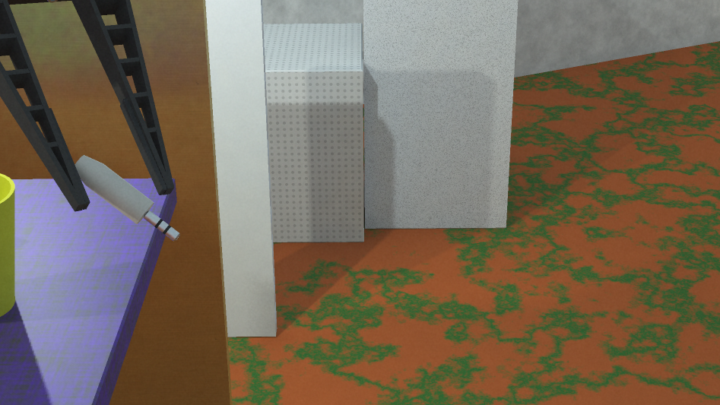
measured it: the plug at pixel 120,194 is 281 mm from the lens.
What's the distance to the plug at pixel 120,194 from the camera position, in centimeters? 28.1
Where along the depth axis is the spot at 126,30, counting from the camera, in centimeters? 30.9
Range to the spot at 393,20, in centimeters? 203.4
